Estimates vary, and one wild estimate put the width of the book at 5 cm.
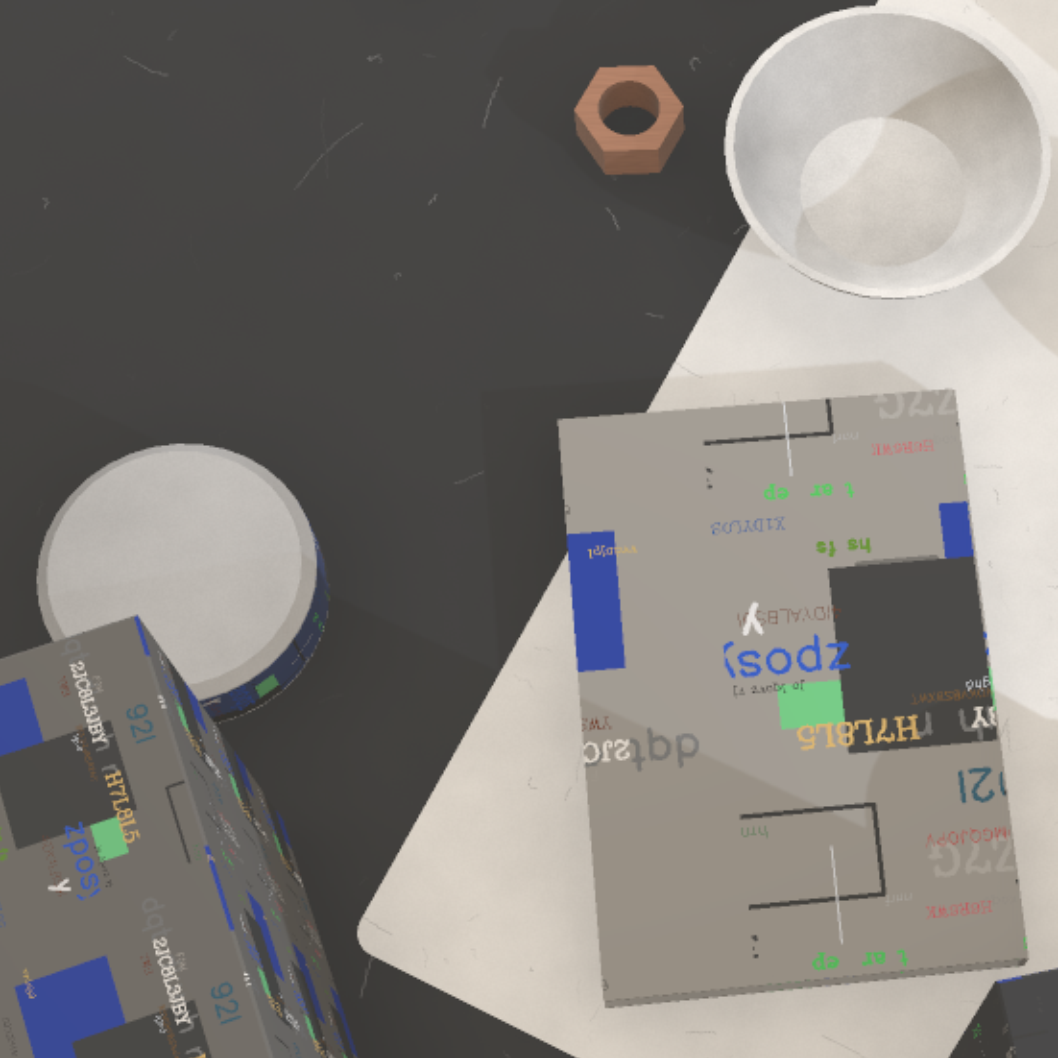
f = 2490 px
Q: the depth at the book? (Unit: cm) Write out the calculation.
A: Physical size ≈ 13.0 cm
Edges: (583, 713), (990, 676)
Apparent size = √((990 - 583)² + (713 - 676)²) = 409 px
Distance = focal length · physical size / apparent size = 2490 · 13.0 / 409 = 79.1 cm
